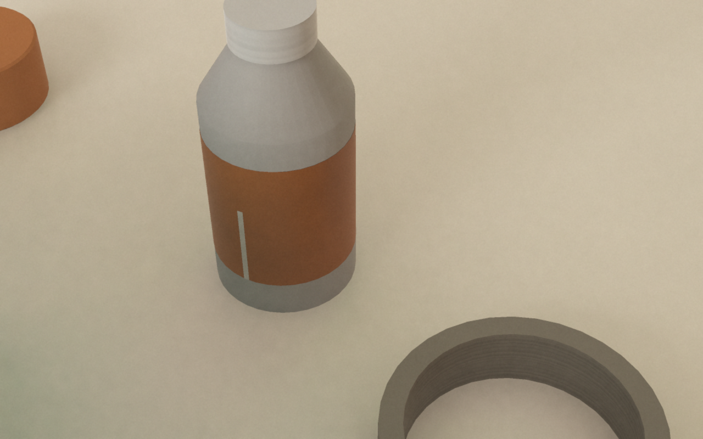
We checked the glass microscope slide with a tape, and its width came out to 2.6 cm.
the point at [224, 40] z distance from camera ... 54.9 cm
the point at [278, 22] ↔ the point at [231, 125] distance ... 3.8 cm
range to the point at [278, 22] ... 35 cm
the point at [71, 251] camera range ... 44.4 cm
